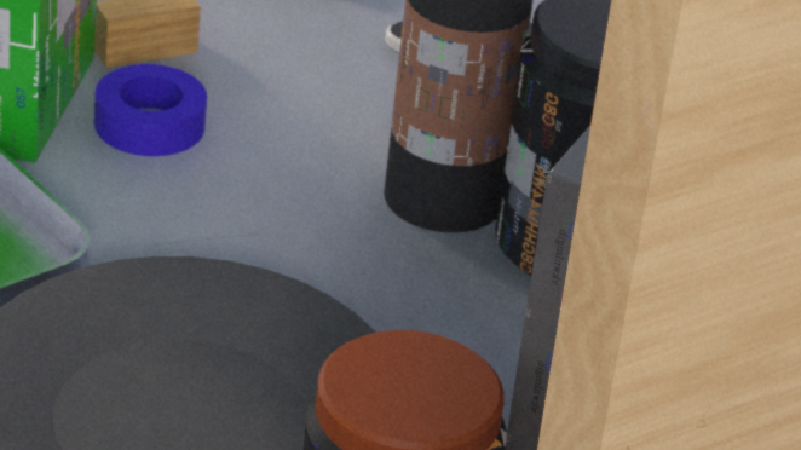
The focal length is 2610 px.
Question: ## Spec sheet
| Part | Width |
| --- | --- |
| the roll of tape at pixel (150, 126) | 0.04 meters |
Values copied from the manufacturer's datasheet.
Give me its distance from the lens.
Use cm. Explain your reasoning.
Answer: Actual span: about 4.0 cm (your figure)
Edge pixels: (94, 110), (206, 110)
Span in pixels = 206 - 94 = 112 px
Distance from the camera = focal length * actual span / span in pixels = 2610 * 4.0 / 112 = 93.2 cm
